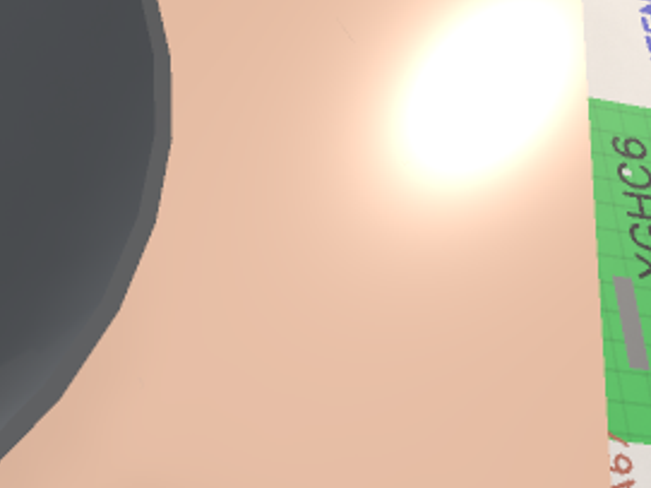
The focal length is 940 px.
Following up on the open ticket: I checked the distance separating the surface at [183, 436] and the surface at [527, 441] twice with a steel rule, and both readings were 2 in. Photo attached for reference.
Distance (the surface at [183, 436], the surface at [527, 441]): 2 in
